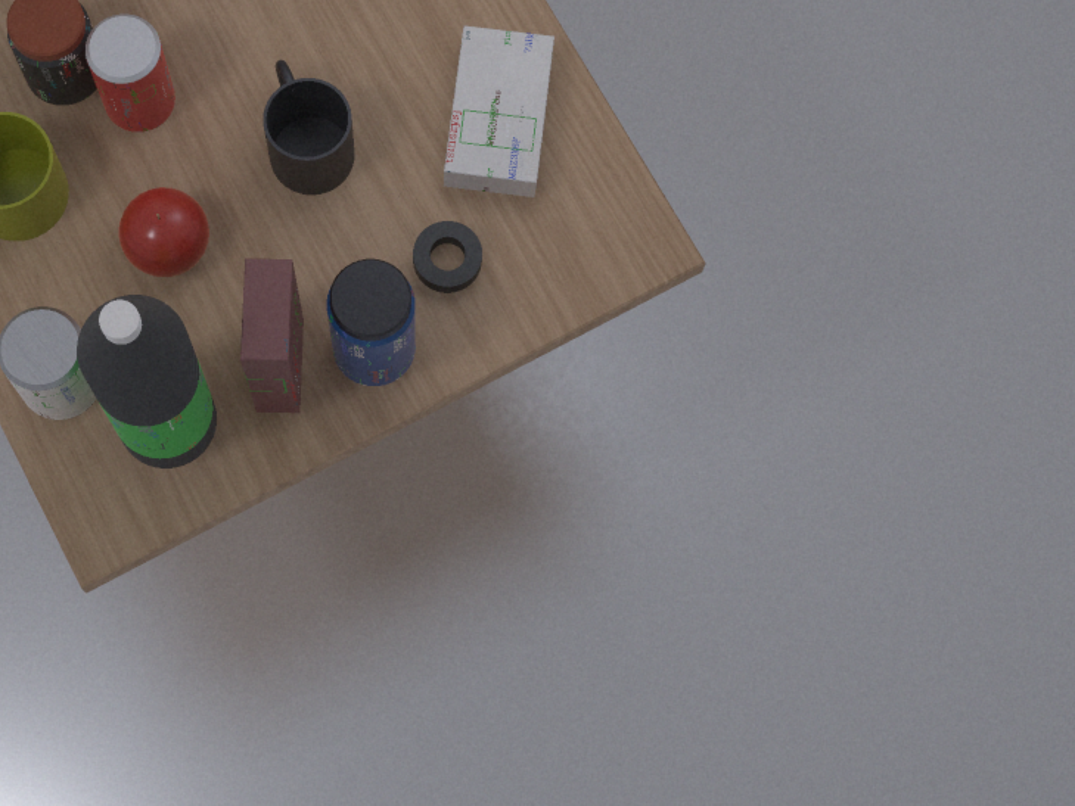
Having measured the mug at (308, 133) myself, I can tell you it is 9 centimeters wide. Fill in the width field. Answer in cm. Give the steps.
Real size ~ 9.0 cm (from the question)
There's nothing to calculate: the width is 9.0 cm.
